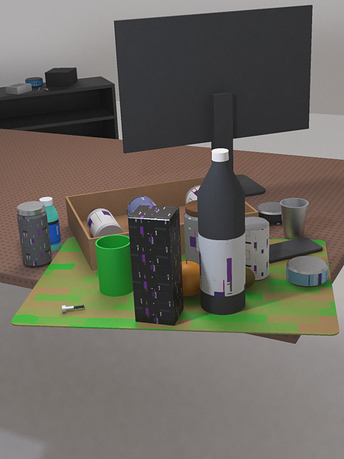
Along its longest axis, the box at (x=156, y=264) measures 0.22 metres.
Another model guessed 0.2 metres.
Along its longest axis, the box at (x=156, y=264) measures 0.22 metres.
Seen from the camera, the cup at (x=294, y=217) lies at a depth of 1.63 metres.
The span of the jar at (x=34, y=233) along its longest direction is 0.15 metres.
